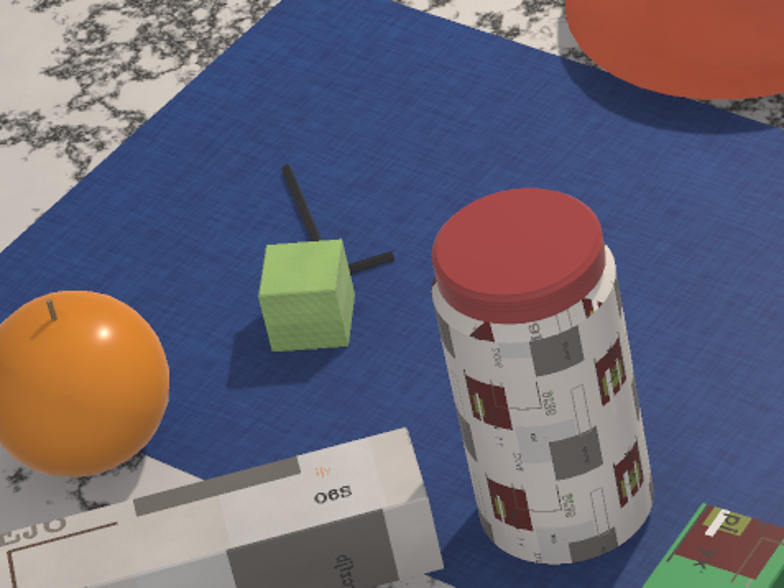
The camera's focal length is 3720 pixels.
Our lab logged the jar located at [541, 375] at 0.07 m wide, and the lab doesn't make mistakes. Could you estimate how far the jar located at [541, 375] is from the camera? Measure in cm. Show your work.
Physical size ≈ 7.0 cm, as given
Edge pixels: (455, 393), (630, 358)
Apparent size = √((630 - 455)² + (393 - 358)²) = 178 px
Distance from the camera = focal length × physical size / apparent size = 3720 × 7.0 / 178 = 146.3 cm
